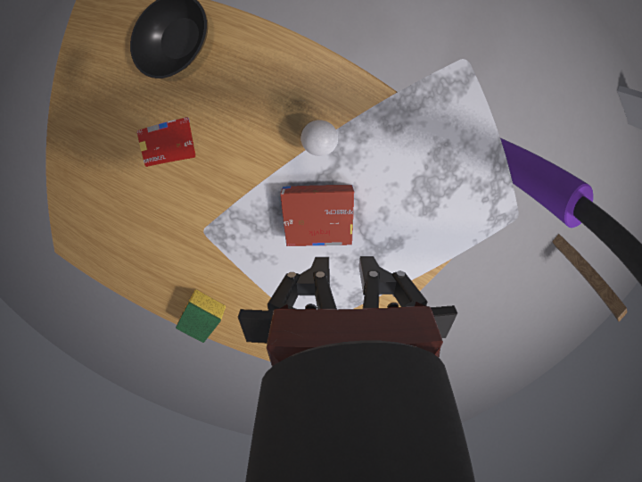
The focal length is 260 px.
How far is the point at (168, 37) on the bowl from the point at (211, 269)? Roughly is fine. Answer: Roughly 34 centimetres.
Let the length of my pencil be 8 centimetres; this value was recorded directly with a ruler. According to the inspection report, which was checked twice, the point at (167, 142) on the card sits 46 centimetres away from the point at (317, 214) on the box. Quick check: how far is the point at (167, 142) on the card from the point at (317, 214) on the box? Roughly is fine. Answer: 46 centimetres.
